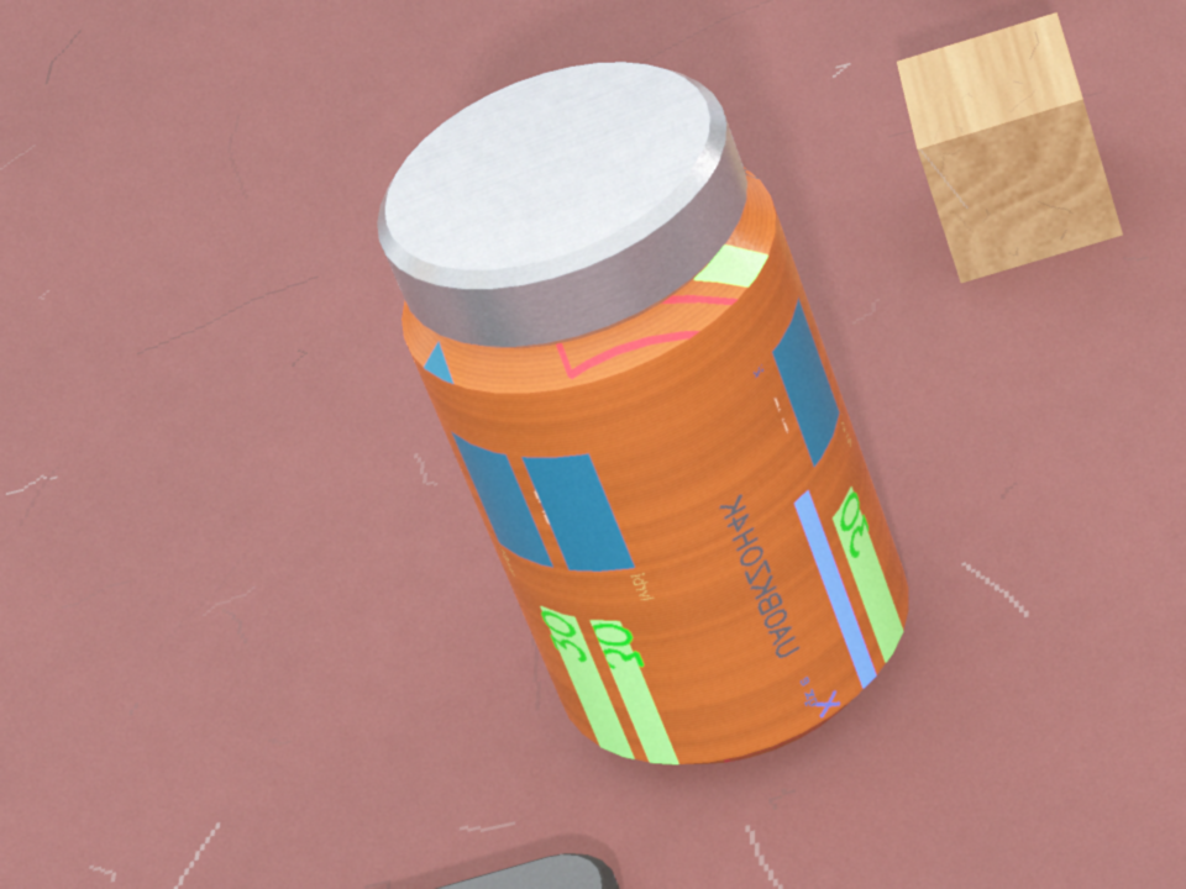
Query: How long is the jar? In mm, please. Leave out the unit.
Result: 113
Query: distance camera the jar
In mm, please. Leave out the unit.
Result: 605
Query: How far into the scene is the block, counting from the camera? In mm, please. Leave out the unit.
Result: 720
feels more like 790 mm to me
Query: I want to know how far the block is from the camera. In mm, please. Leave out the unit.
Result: 720
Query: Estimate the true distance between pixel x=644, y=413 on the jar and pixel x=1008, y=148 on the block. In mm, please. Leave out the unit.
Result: 141
